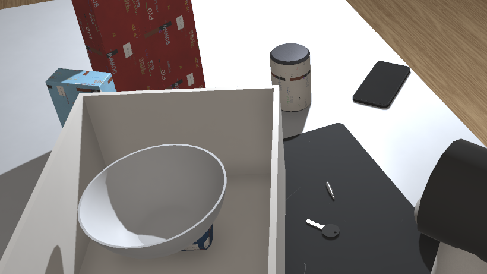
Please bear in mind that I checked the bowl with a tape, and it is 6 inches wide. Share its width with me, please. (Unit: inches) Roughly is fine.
6 inches

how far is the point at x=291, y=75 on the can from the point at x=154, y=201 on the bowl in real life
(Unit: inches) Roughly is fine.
Roughly 12 inches

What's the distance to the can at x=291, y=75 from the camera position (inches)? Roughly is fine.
Roughly 34 inches

